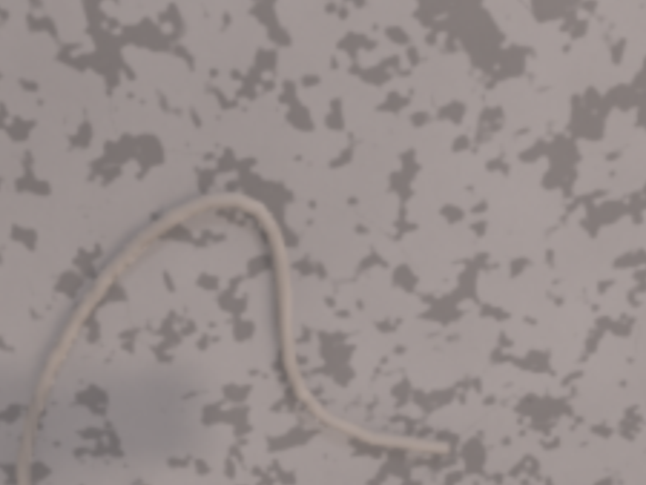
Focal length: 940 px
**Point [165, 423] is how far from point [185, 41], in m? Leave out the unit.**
0.086

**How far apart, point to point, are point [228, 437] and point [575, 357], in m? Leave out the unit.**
0.078

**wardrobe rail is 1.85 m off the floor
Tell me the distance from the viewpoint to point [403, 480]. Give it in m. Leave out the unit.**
0.221

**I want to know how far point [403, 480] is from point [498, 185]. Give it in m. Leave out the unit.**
0.075

